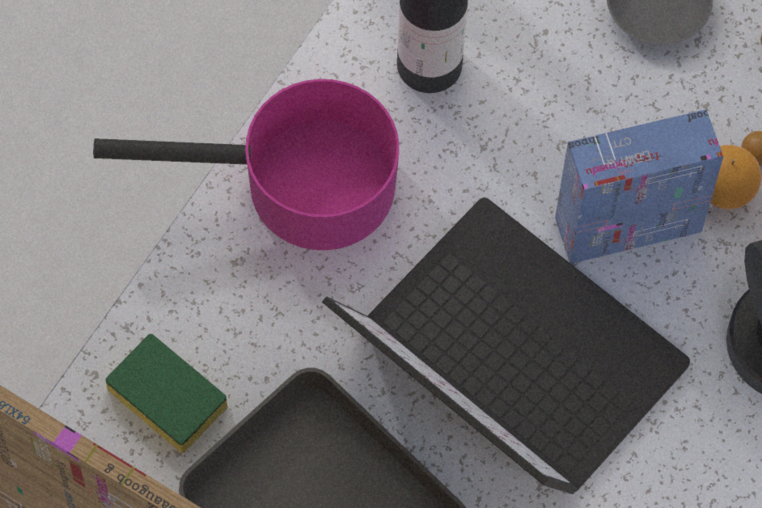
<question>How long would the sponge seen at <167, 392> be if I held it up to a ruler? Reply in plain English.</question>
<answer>That's around 0.12m.</answer>
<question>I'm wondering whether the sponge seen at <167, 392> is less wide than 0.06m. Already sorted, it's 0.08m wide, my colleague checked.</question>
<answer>No</answer>
